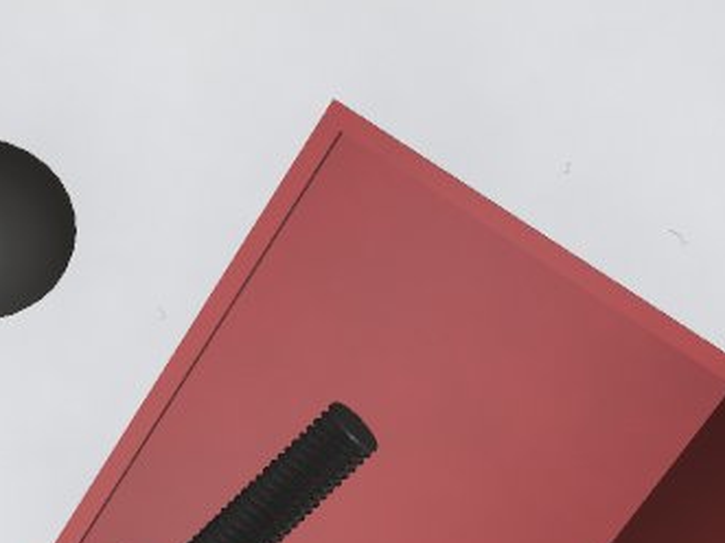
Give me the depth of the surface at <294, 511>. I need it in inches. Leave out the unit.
7.7
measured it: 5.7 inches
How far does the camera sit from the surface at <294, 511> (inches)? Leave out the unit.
5.7
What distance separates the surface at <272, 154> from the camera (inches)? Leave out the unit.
6.1
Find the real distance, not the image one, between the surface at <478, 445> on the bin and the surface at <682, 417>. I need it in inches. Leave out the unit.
1.5
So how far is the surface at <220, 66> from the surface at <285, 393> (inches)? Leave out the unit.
2.5
